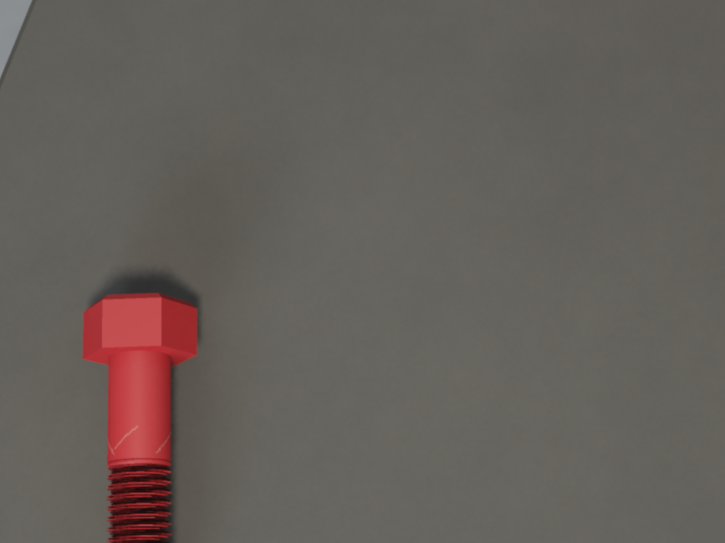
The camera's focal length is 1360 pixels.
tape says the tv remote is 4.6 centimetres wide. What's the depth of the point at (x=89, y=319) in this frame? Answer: 34.1 centimetres
